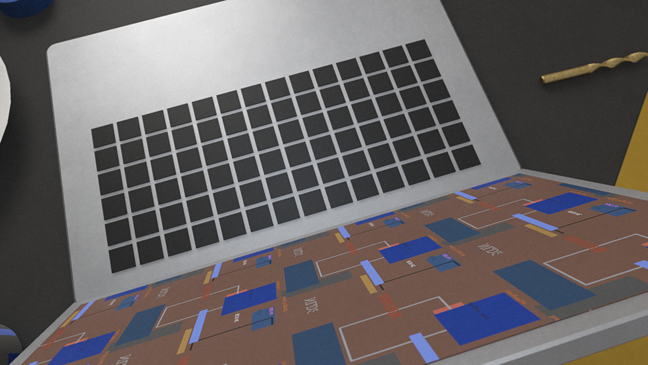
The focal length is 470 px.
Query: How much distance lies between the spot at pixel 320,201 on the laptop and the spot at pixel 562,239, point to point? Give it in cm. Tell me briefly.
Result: Straight line: 16.5 cm.
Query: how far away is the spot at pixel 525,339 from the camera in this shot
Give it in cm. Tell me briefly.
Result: Estimated at 13.8 cm.
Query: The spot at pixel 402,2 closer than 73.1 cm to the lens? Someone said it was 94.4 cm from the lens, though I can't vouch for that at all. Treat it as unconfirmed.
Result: Yes.
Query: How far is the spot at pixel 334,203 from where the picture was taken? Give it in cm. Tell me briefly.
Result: Estimated at 32.6 cm.
